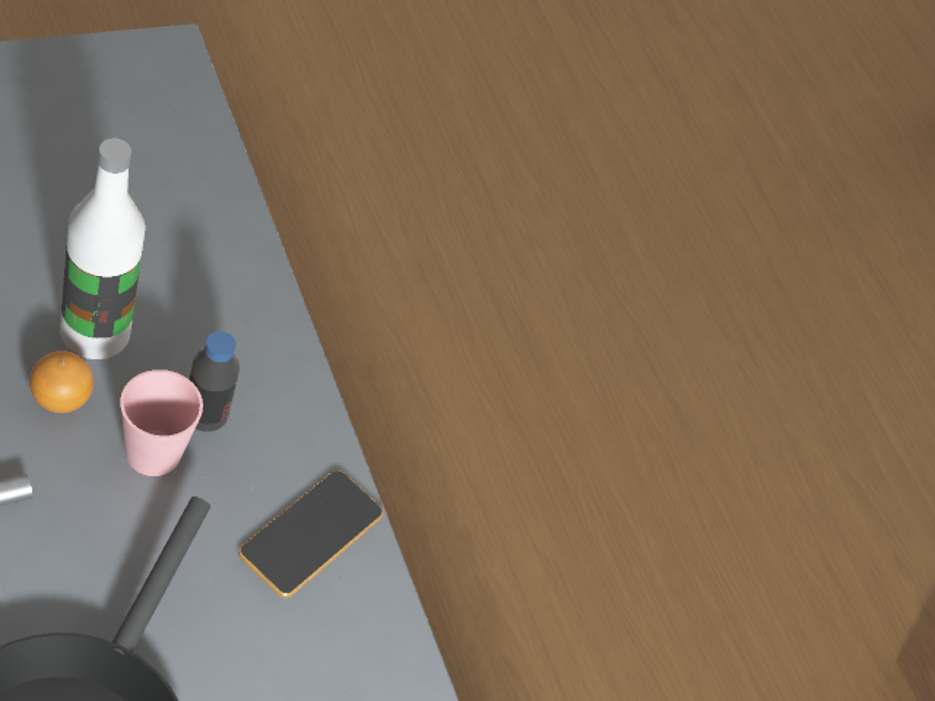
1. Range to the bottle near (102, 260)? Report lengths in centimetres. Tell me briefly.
167 cm or so.
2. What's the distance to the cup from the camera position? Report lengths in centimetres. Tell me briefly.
The depth is 175 cm.
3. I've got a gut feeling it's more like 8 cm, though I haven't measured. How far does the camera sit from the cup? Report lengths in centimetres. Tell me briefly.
It's about 175 cm away.
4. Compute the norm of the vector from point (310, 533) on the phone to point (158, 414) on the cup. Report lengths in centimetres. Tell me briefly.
I'd say 20 cm.
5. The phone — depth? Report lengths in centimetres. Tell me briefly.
Somewhere near 174 cm.
